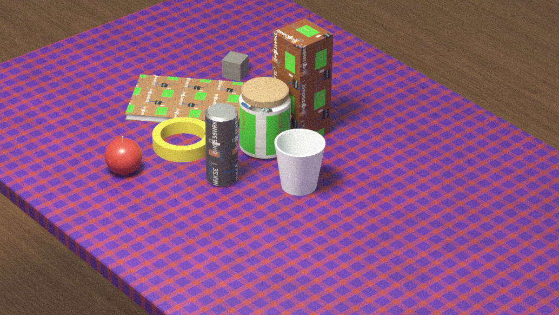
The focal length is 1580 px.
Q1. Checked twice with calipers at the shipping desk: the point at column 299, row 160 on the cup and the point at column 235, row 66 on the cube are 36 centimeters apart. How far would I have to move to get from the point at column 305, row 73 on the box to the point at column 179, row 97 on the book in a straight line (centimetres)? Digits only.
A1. 26

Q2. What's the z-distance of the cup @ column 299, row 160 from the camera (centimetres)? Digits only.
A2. 233

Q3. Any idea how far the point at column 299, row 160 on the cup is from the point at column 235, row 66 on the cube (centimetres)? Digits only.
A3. 36

